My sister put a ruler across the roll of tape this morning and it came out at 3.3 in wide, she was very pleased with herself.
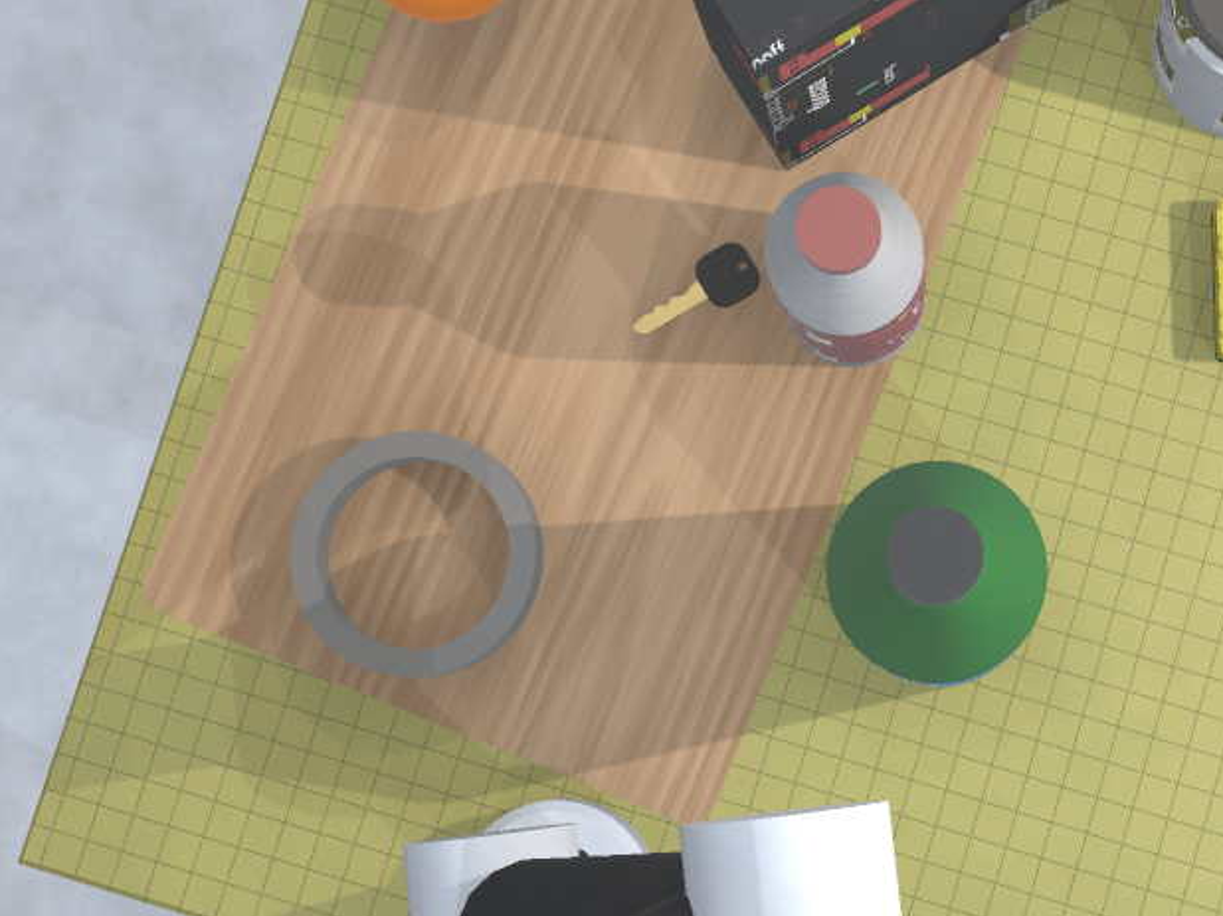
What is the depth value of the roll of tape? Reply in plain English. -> The camera sees the roll of tape at a depth of 41 in.
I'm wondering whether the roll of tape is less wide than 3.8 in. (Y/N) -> Y
